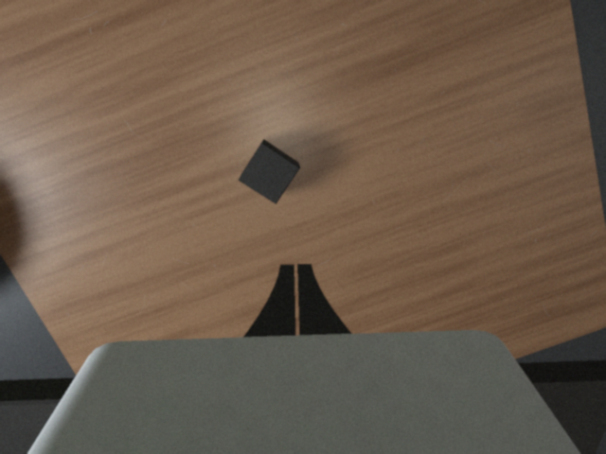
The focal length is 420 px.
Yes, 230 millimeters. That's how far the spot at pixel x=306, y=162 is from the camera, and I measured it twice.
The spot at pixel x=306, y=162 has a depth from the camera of 230 millimeters.
